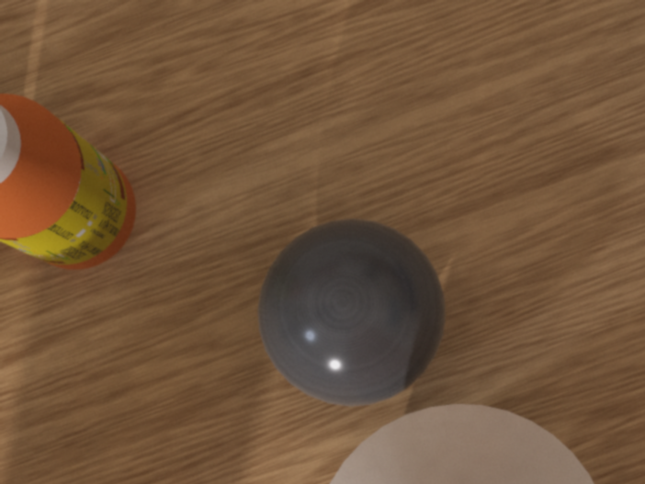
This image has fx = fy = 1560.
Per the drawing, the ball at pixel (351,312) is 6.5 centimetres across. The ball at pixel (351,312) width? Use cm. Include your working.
Actual size ~ 6.5 cm (from the question)
So the width is 6.5 cm.
